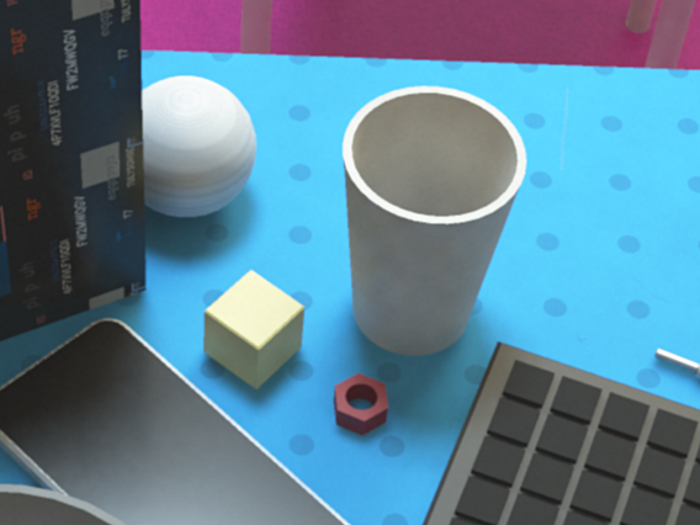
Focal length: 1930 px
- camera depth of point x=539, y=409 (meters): 0.727
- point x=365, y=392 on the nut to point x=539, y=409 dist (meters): 0.067
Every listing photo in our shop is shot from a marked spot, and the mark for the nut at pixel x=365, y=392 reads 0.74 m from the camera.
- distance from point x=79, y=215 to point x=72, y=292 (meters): 0.044
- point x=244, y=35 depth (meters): 1.832
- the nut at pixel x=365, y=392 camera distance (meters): 0.74
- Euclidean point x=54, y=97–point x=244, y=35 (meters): 1.181
